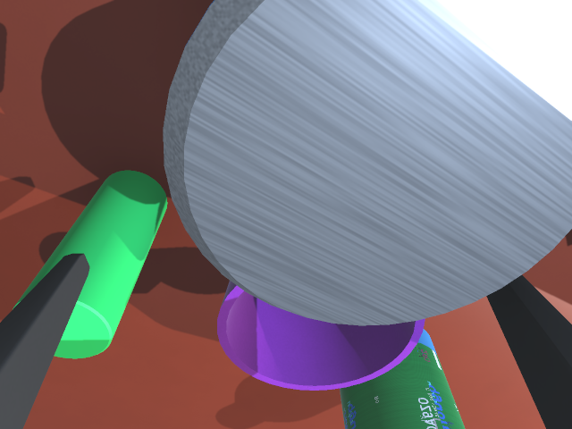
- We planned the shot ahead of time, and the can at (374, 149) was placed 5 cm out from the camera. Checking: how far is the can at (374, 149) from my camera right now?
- No need to estimate: it's 5 cm.
